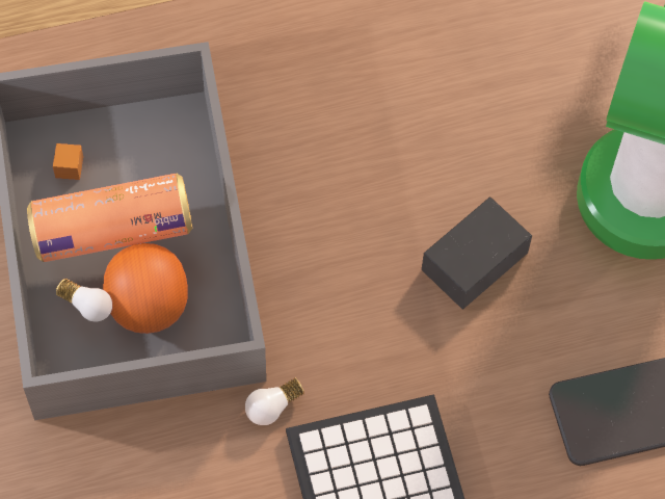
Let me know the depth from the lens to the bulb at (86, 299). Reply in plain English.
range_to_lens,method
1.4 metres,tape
That's 1.4 metres.
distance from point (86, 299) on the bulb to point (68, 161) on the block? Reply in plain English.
Straight line: 0.15 metres.
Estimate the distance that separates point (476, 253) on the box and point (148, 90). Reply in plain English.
Straight line: 0.3 metres.
